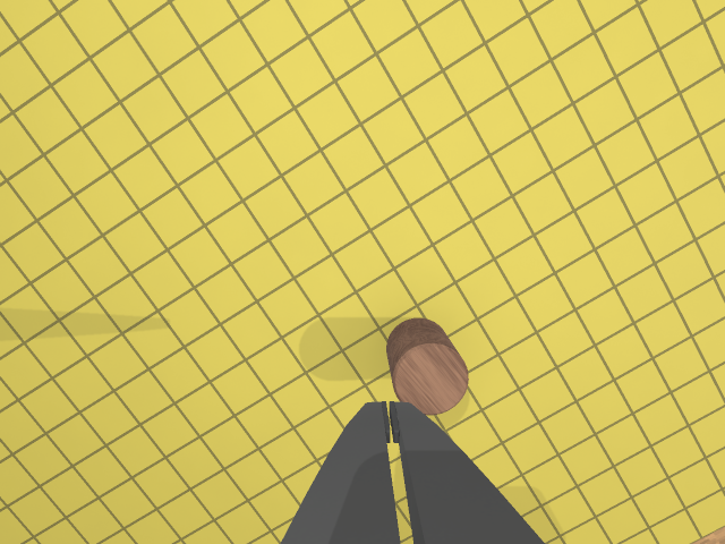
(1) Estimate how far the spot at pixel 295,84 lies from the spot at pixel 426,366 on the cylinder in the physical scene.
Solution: 6 inches.
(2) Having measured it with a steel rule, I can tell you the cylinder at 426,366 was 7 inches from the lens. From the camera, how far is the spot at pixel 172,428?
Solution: 8.9 inches.
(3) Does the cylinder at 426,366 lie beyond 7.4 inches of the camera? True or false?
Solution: False.
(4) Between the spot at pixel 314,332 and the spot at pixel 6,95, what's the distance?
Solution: 7.2 inches.
